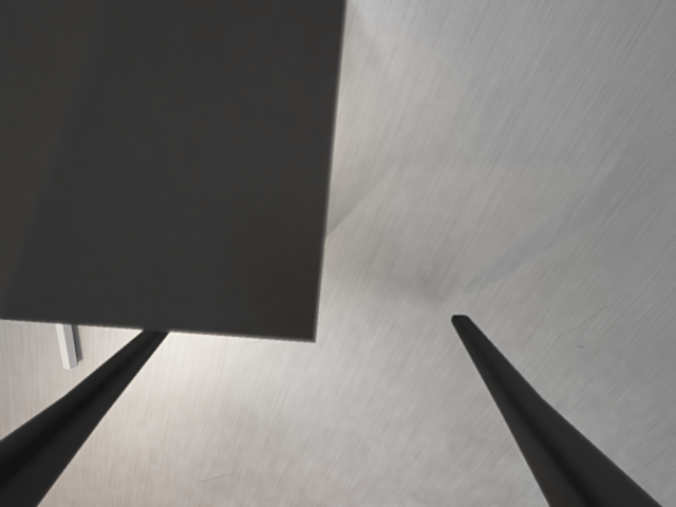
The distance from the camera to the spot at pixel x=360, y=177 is 11.1 cm.
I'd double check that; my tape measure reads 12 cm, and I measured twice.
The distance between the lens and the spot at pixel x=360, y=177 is 12 cm.
